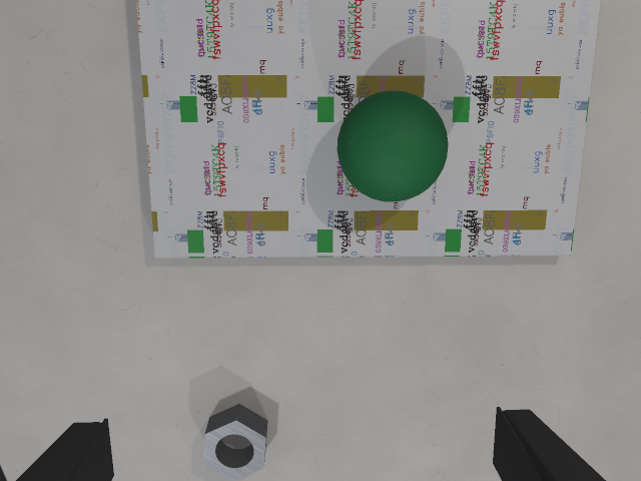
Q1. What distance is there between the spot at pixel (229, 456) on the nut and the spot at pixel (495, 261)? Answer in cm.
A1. 21.3 cm

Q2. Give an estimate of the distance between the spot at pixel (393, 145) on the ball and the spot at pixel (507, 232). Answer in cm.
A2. 11.1 cm

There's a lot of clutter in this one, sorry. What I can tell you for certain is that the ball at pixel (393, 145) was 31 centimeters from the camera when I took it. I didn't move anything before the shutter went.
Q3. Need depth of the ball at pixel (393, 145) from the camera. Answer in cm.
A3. 31 cm

